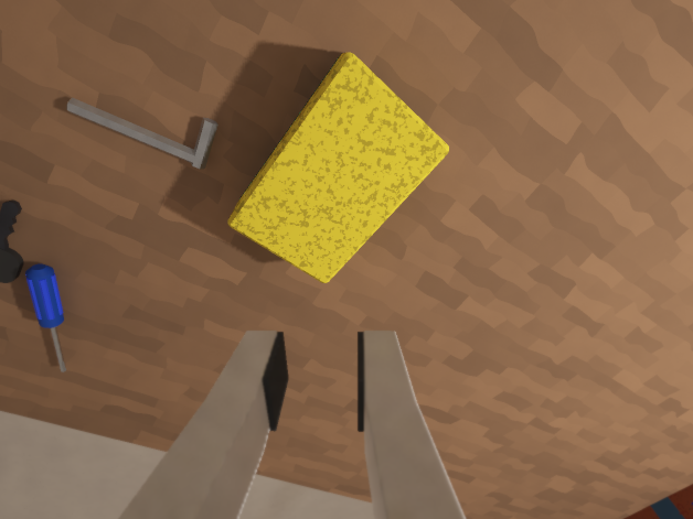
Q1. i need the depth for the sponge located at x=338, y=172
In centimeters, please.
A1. 16

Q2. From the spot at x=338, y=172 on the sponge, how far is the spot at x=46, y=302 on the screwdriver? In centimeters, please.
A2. 20

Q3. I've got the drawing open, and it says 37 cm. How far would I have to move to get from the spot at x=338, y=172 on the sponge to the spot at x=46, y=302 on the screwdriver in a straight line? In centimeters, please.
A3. 37

